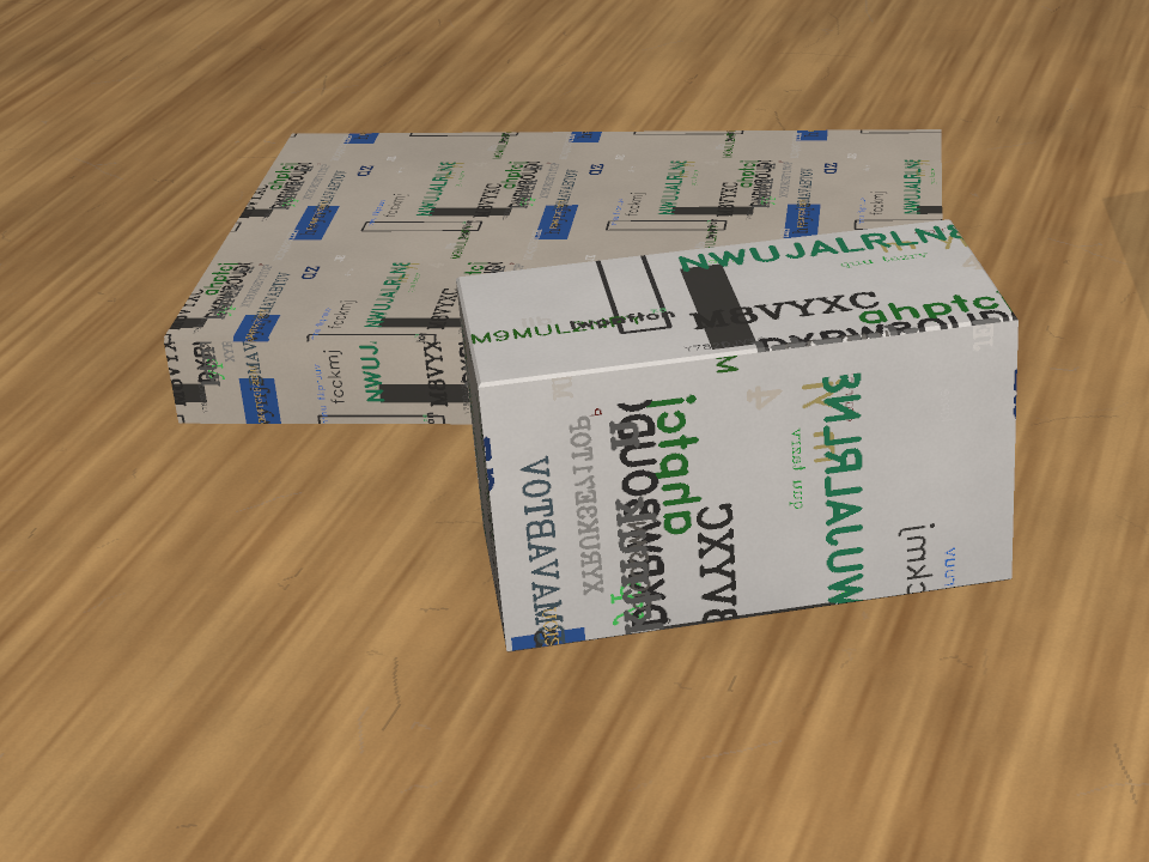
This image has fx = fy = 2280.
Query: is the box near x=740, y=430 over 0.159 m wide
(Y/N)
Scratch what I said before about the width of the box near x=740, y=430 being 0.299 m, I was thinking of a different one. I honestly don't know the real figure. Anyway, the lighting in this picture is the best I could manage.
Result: N
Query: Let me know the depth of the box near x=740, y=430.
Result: About 0.547 m
